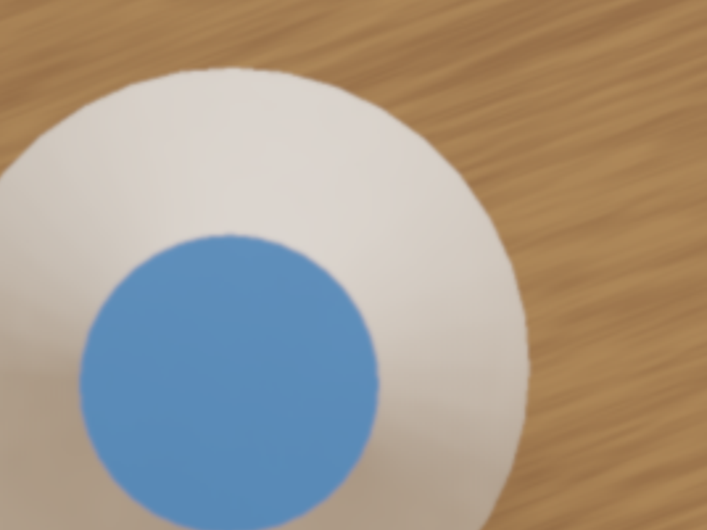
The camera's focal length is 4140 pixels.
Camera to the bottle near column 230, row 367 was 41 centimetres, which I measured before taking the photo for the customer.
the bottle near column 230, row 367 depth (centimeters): 41
